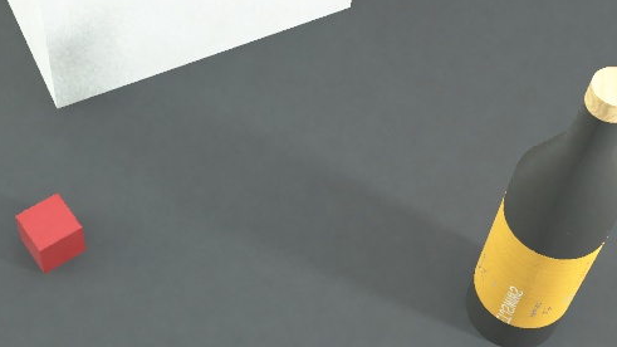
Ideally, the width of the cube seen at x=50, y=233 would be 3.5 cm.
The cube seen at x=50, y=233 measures 4.5 cm across.
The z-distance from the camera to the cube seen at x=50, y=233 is 97.2 cm.
